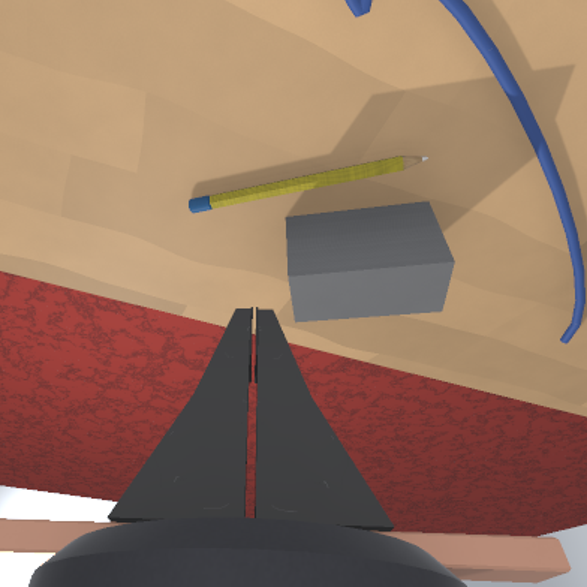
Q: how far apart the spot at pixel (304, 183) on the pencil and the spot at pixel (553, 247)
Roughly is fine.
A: 18 cm
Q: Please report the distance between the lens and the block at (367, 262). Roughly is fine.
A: 23 cm
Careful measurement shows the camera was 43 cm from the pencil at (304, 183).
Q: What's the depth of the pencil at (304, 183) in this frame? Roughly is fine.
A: 43 cm
